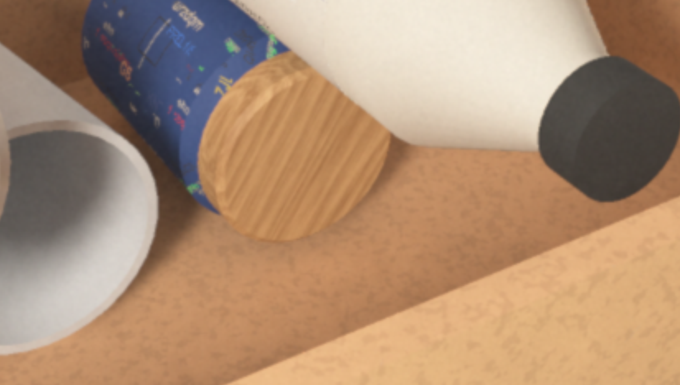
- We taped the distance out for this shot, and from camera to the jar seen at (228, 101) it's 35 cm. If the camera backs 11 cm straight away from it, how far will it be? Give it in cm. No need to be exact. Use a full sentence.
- Going by the figure you gave, it's 46 cm.
